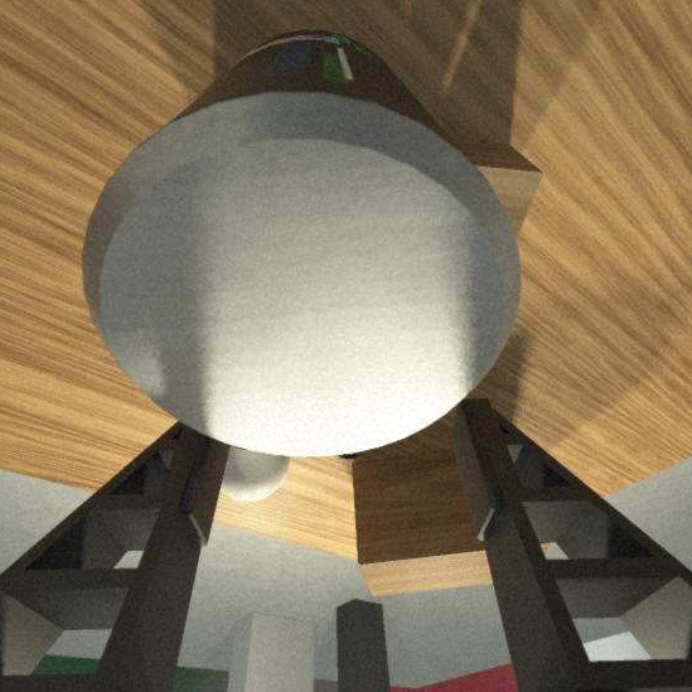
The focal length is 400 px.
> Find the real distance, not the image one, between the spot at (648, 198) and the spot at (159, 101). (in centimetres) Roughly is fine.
19 cm.
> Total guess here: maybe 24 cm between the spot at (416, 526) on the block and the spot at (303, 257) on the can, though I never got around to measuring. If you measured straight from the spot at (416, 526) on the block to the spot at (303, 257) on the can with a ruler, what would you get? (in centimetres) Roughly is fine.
23 cm.
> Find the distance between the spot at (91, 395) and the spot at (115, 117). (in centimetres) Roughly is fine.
16 cm.
